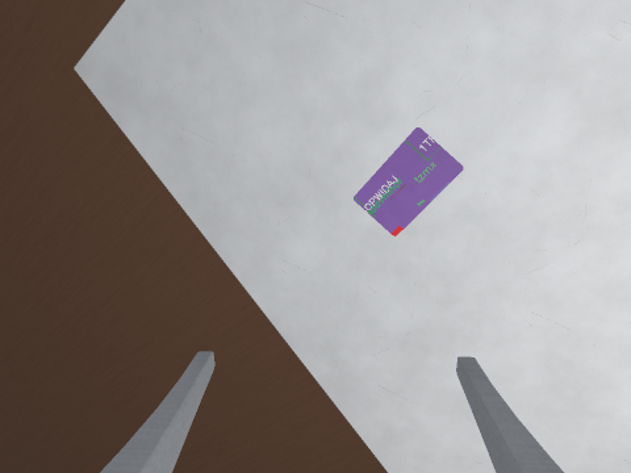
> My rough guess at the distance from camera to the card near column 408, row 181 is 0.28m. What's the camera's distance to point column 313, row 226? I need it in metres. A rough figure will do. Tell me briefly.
Maybe 0.4m.
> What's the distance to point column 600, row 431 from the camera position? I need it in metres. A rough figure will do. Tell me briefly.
Roughly 0.38m.
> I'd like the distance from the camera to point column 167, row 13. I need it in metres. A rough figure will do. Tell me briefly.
It's 0.38m away.
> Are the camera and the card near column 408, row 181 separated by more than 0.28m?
Yes.
